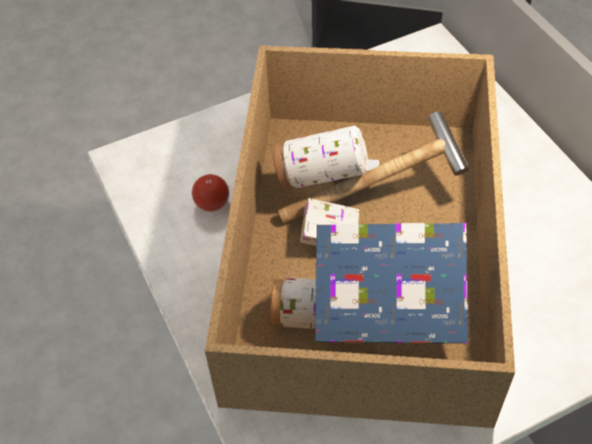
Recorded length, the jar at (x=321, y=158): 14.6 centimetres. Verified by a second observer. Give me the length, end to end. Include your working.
Physical size = 14.6 cm (from the question)
There's nothing to calculate: the length is 14.6 cm.
